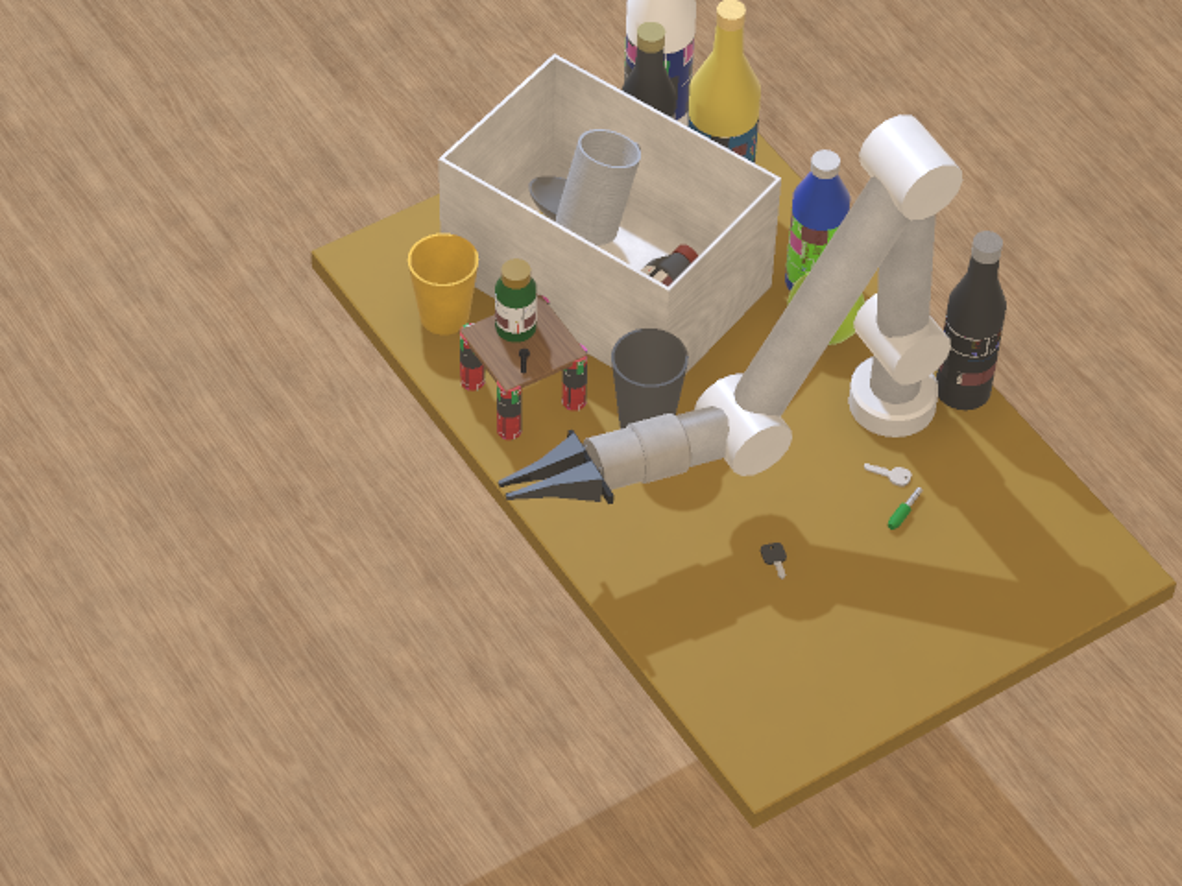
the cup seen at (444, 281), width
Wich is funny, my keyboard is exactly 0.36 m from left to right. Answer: Close to 0.06 m.
